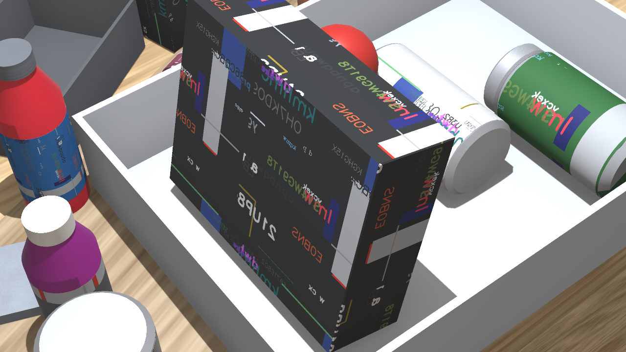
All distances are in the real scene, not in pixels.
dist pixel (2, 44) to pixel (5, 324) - 195 mm
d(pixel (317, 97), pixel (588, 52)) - 336 mm
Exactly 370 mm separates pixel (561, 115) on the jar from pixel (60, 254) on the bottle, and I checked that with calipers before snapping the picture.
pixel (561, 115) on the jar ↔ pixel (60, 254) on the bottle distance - 370 mm
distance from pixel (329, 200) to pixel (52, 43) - 413 mm
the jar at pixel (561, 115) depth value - 725 mm
